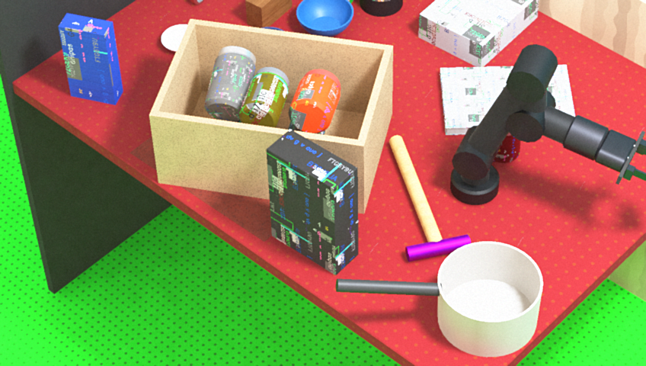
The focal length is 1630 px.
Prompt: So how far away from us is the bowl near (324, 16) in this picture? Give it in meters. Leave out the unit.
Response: 3.25

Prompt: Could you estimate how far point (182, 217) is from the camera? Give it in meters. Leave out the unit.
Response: 3.74

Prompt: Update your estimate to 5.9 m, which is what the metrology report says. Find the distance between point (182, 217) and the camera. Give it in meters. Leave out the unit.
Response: 5.9

